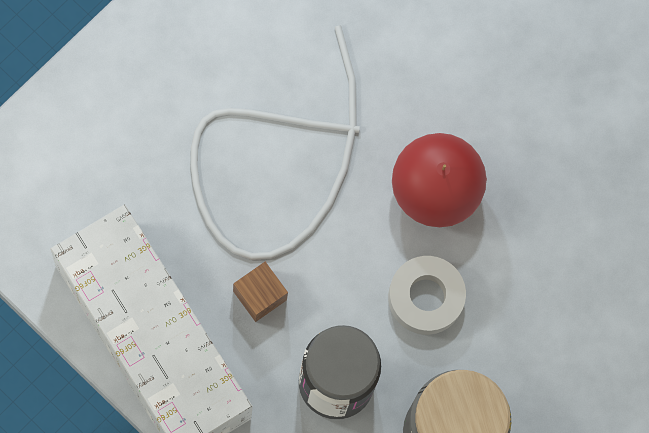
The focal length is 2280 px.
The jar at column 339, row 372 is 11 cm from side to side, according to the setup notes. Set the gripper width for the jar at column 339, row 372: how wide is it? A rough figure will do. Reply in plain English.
11 cm wide.

